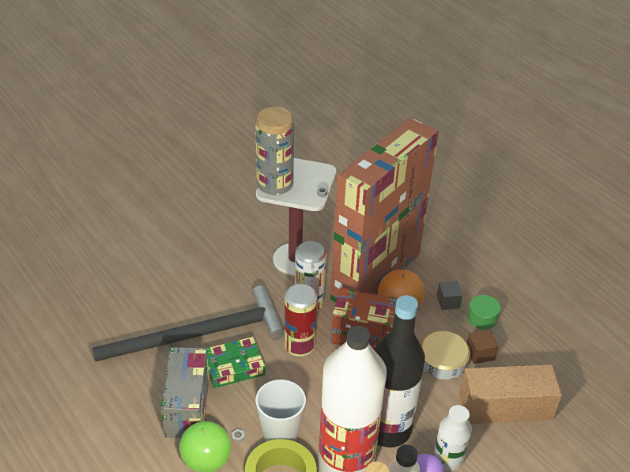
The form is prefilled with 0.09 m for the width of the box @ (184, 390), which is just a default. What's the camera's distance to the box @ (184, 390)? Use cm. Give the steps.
Physical span: about 6.7 cm
Endpoints: (164, 390), (206, 395)
Apparent span = sqrt((206 - 164)^2 + (395 - 390)^2) = 42 px
Focal length: about 950 px
Depth = focal length * physical span / apparent span = 950 * 6.7 / 42 = 151.5 cm
